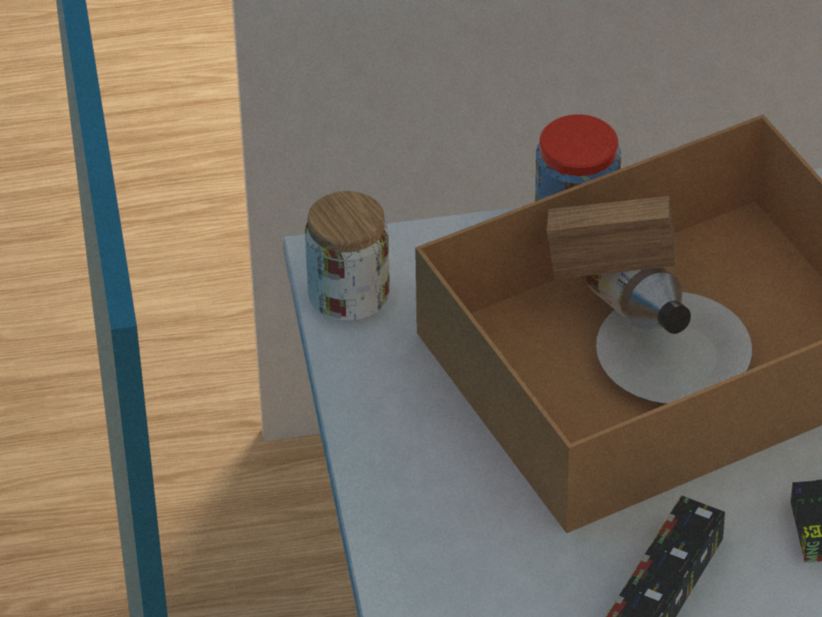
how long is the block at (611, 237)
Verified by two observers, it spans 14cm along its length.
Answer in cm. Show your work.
True size ≈ 14.0 cm (given)
No estimate is needed, so the answer is 14.0 cm.
